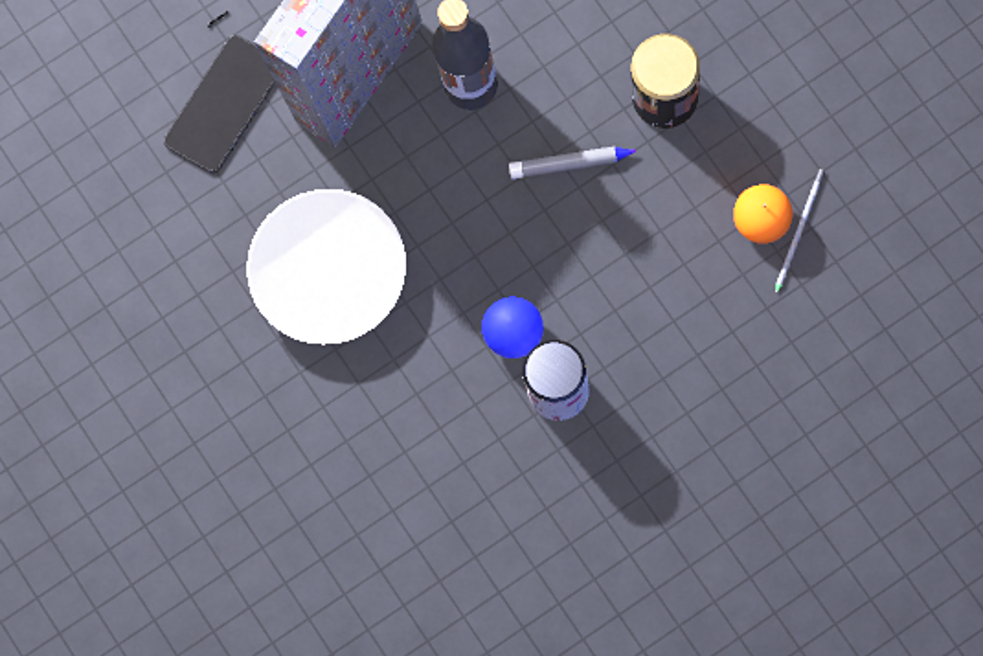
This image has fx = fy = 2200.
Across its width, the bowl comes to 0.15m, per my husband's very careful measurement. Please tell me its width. 0.15m
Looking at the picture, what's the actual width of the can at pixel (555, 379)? about 0.05m
